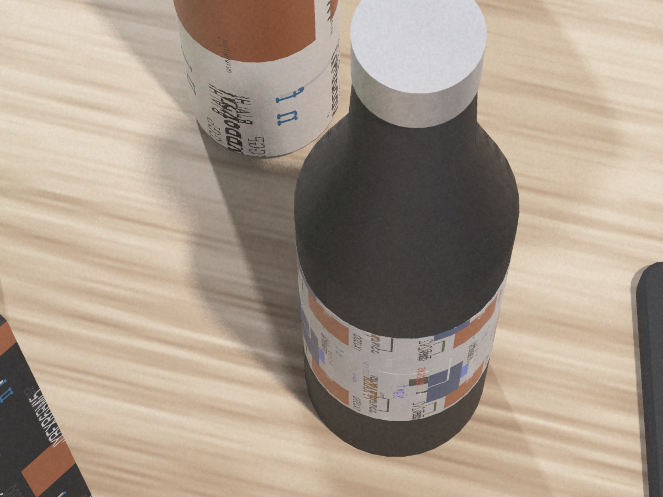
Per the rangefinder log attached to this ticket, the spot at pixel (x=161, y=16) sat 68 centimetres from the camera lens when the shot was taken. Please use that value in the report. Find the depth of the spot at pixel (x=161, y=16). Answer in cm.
68 centimetres.

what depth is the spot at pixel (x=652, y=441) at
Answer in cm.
60.7 centimetres.

